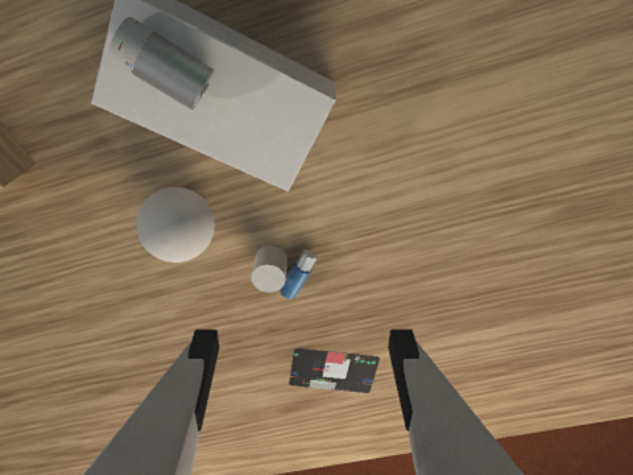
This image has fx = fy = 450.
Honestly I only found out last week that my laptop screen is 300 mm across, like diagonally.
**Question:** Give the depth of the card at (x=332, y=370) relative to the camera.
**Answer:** 457 mm

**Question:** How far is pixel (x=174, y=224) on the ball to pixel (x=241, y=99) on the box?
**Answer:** 100 mm

